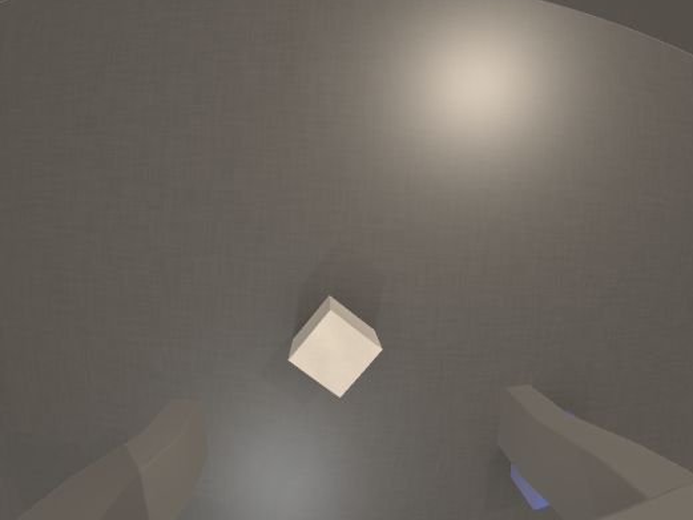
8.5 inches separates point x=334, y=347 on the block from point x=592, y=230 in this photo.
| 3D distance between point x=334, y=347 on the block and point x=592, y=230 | 8.5 inches |
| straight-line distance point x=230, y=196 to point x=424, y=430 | 8.7 inches |
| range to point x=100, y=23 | 9.8 inches |
